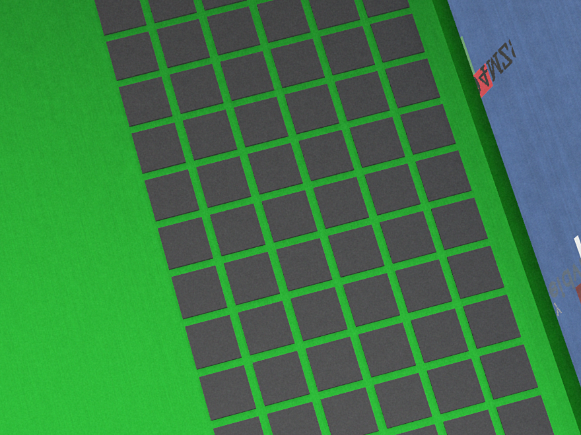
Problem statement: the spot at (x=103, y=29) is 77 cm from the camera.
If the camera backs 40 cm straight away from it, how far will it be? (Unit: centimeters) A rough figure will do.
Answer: 117
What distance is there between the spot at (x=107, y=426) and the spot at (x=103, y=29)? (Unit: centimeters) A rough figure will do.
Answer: 15
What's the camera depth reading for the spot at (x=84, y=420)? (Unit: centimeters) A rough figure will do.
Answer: 72
